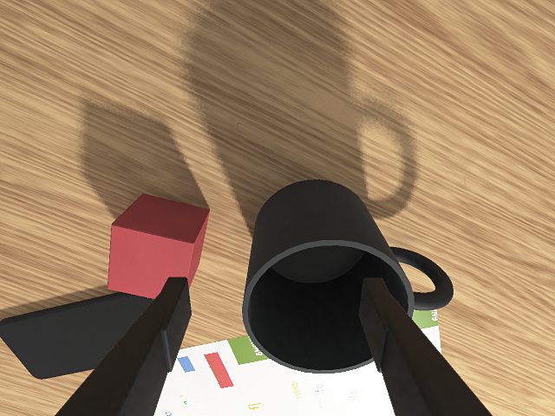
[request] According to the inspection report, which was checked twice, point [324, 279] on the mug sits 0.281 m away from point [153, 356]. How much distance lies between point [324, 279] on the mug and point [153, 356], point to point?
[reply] 0.281 m
